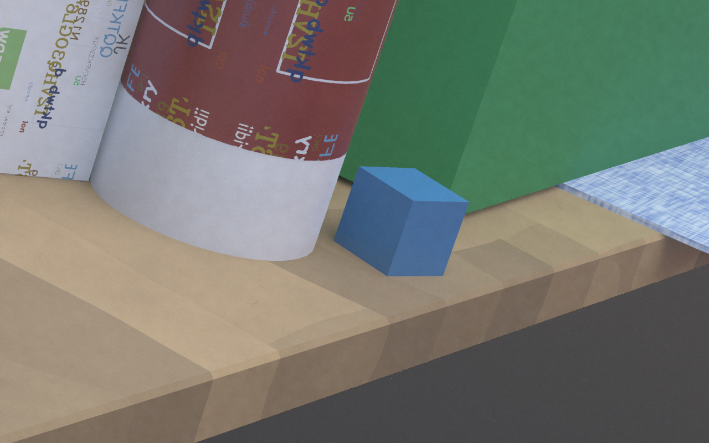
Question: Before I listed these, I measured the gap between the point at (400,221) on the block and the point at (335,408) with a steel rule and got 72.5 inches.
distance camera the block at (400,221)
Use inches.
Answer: It's 31.2 inches away.

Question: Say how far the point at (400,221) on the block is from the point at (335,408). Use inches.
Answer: 72.5 inches, as you mentioned.

